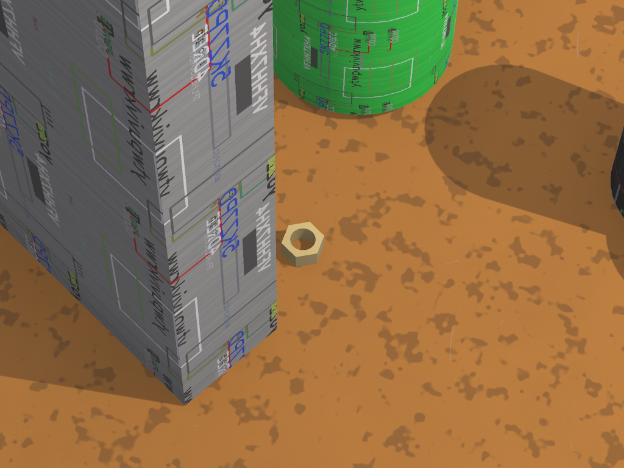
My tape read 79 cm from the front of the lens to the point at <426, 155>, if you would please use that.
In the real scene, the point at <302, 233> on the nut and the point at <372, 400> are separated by 8.2 cm, point to point.
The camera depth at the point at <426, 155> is 79 cm.
